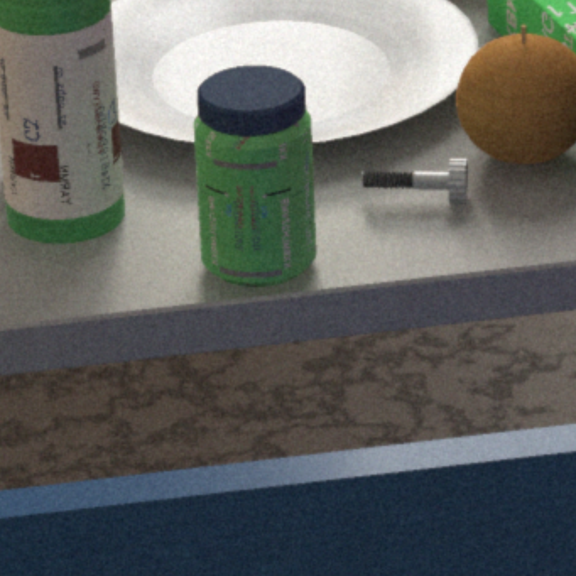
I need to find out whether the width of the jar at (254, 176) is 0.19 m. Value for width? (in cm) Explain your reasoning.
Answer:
Depth ~ 173.6 cm
Edges: (196, 178), (312, 173)
Apparent size = sqrt((312 - 196)**2 + (178 - 173)**2) = 116 px
Focal length ~ 3390 px
Physical size = depth * apparent size / focal length = 173.6 * 116 / 3390 = 5.9 cm
